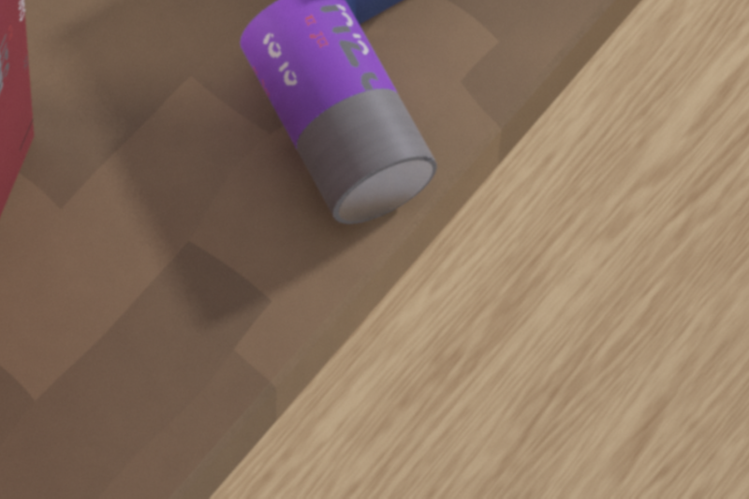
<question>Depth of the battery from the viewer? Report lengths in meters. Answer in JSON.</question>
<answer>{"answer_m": 1.105}</answer>
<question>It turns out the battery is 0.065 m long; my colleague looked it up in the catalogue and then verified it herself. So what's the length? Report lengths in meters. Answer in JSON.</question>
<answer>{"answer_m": 0.065}</answer>
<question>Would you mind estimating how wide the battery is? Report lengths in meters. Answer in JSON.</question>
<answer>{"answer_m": 0.031}</answer>
